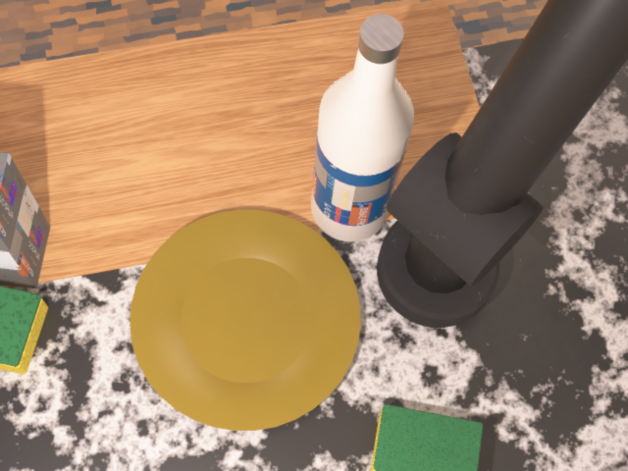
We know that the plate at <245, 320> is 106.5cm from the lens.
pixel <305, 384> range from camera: 103.3cm
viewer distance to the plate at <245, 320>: 106.5cm
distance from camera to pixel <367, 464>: 101.8cm
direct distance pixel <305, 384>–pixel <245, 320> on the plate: 9.8cm
